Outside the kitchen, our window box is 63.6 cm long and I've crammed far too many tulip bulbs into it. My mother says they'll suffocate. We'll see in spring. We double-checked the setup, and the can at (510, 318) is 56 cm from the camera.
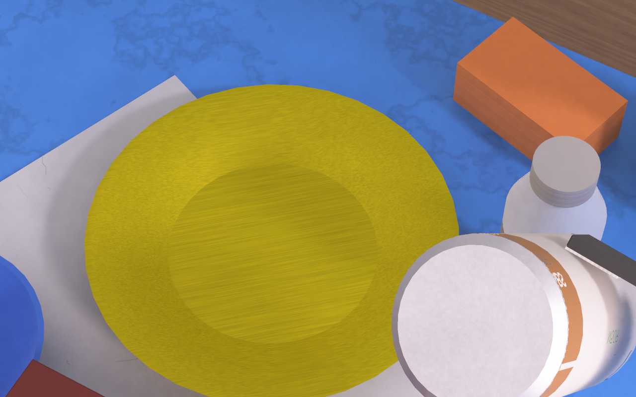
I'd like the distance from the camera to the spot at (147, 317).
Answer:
Depth: 79.3 cm.
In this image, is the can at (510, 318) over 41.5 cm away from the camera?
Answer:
Yes.
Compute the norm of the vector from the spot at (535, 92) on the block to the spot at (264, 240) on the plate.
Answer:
16.4 cm
